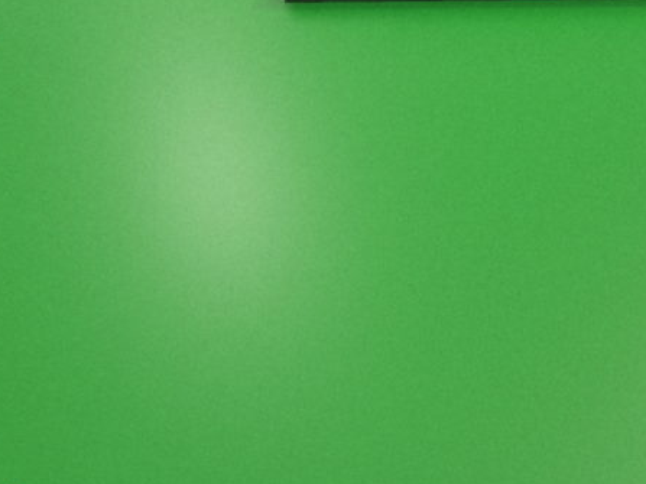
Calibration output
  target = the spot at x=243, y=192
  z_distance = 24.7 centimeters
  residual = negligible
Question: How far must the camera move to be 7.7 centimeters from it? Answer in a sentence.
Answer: Going by the figure you gave, it's 17 centimeters.

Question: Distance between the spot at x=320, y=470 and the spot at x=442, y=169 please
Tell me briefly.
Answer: Straight line: 11.8 centimeters.

